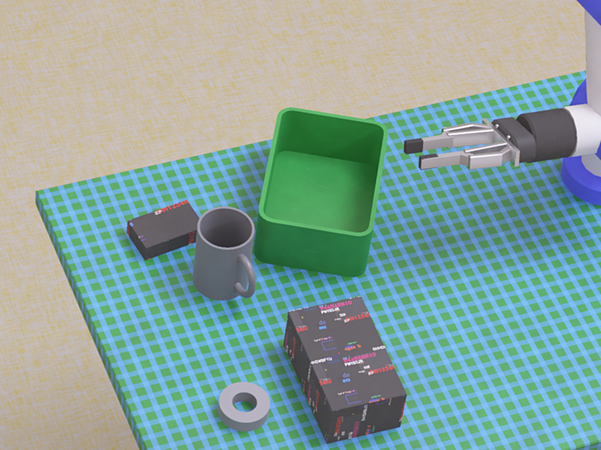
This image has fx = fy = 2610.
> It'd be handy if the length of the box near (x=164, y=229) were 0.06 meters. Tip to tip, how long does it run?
The true length of the box near (x=164, y=229), not its pixel size, is 0.1 meters.
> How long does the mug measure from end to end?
The overall length of the mug works out to 0.12 meters.
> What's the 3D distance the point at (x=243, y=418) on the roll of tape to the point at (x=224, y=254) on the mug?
The direct distance between the point at (x=243, y=418) on the roll of tape and the point at (x=224, y=254) on the mug works out to 0.22 meters.
